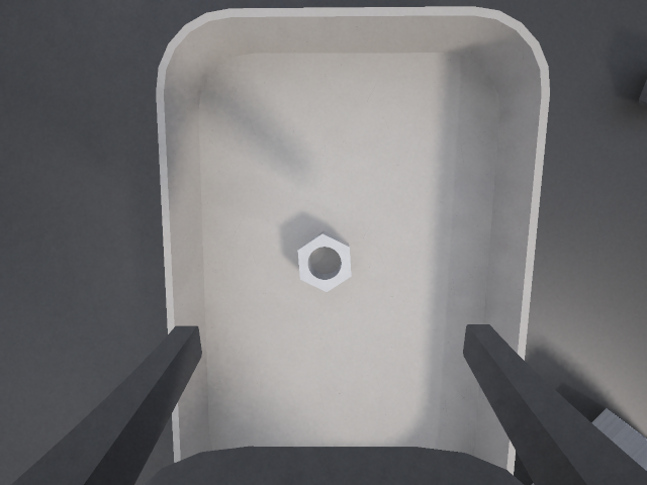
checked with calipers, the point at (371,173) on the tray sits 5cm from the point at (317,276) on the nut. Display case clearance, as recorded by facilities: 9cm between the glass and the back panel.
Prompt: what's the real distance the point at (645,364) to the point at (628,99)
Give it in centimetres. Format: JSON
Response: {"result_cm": 12}

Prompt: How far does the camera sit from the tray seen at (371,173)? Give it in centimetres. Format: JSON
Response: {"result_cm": 15}

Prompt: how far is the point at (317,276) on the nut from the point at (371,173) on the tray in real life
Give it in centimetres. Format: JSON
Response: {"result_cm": 5}

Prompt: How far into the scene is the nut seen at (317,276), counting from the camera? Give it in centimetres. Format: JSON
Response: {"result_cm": 15}

